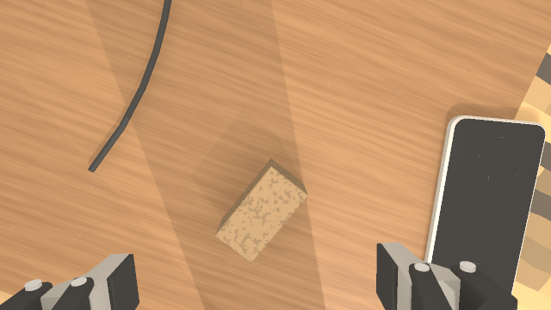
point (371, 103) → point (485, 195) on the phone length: 111 mm
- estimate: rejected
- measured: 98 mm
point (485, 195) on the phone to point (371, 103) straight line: 98 mm
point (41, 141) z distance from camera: 218 mm
